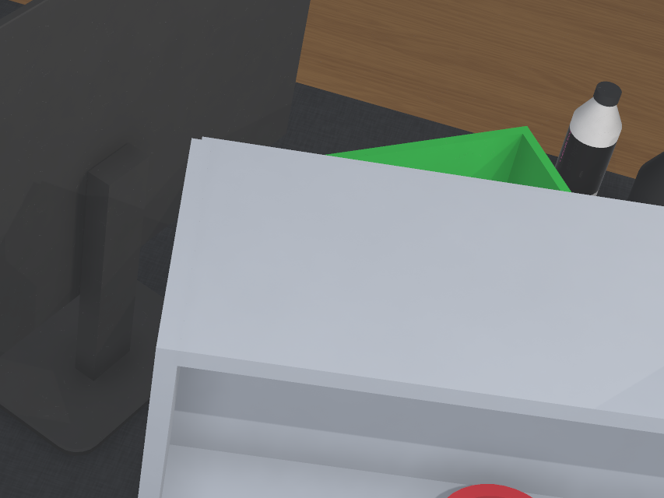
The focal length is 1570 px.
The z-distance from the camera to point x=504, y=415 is 1115 mm.
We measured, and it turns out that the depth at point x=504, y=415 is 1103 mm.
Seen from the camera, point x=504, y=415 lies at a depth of 1103 mm.
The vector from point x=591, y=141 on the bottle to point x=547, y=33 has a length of 1654 mm.
